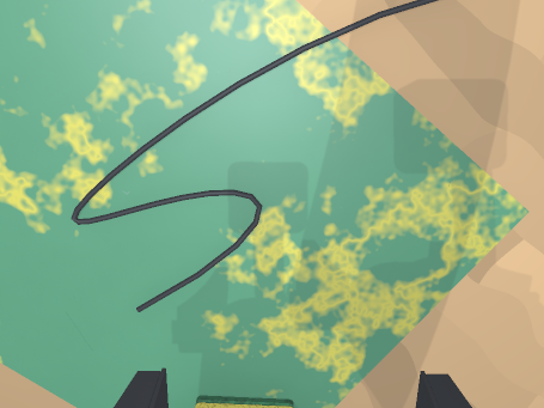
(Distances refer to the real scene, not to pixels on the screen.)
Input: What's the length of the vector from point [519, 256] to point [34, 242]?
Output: 30 cm
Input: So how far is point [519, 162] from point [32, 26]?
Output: 28.5 cm
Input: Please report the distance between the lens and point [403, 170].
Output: 30.3 cm
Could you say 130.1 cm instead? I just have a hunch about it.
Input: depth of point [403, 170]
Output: 30.3 cm
